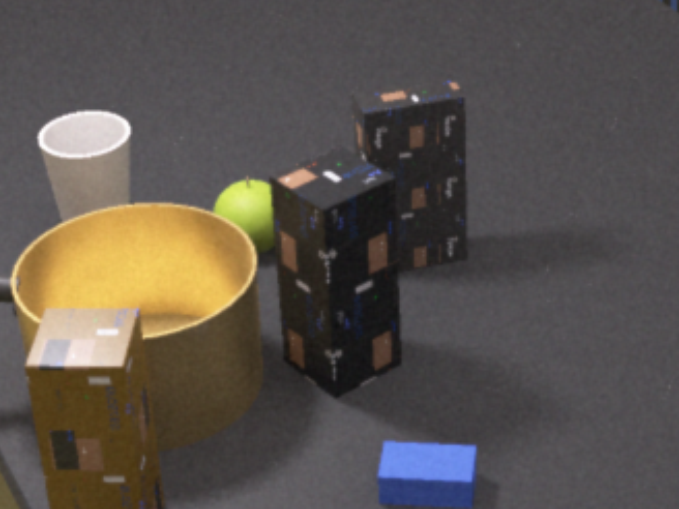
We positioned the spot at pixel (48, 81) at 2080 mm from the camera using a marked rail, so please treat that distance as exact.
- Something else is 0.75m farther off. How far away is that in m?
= 2.83
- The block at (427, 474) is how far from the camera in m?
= 1.45
